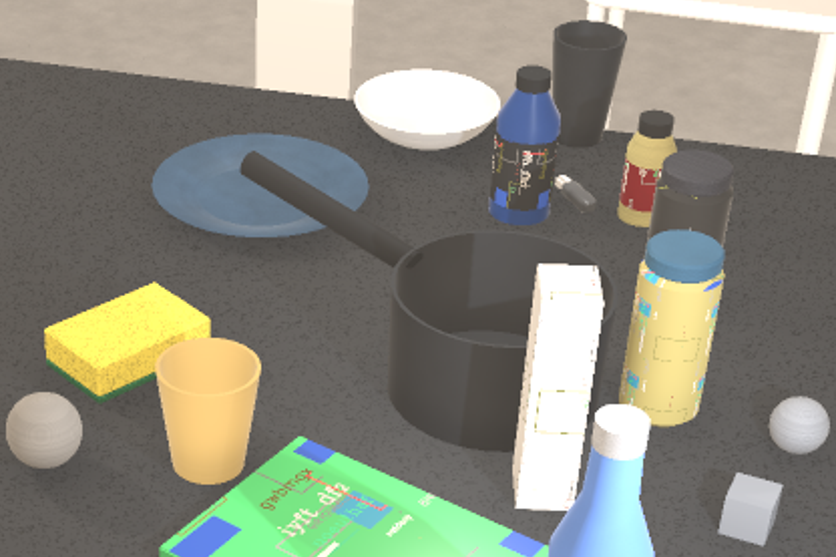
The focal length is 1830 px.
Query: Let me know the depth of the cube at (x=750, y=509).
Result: 1.27 meters
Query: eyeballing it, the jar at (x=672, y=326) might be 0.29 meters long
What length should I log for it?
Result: 0.15 meters
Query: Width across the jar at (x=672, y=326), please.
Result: 0.06 meters
